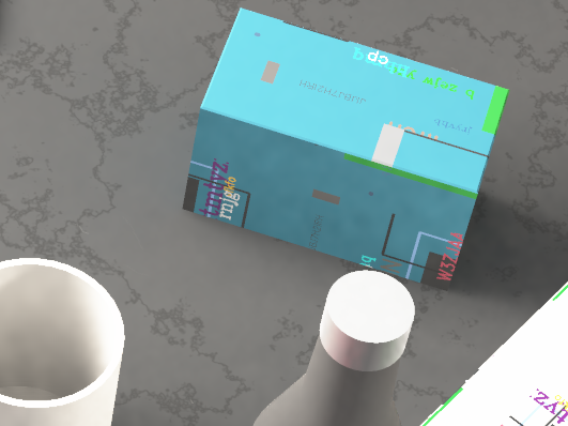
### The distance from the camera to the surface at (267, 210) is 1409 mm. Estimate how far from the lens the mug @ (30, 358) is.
The camera is 1326 mm from the mug @ (30, 358).

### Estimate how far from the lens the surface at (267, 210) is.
The depth is 1409 mm.

